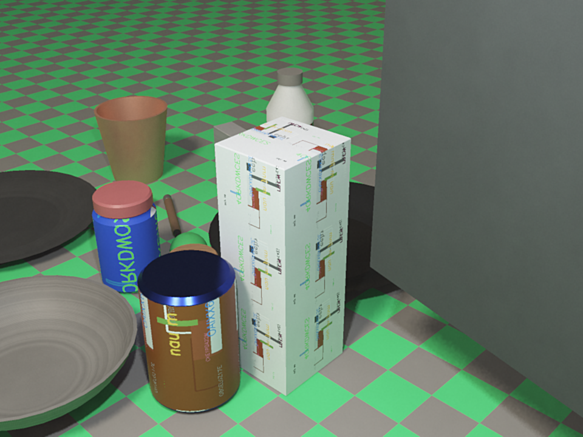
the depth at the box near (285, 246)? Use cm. 52.1
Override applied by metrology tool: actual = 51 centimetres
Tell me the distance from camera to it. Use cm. 51
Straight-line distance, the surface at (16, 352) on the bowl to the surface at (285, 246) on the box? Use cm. 27.1
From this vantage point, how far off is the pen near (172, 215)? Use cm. 81.6
